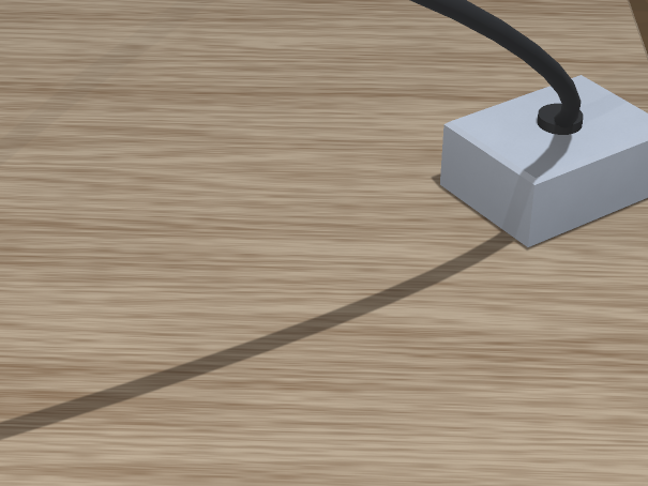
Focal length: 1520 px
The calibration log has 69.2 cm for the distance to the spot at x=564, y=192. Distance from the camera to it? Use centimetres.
69.2 cm.
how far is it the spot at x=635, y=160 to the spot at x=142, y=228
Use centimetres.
23.2 cm.
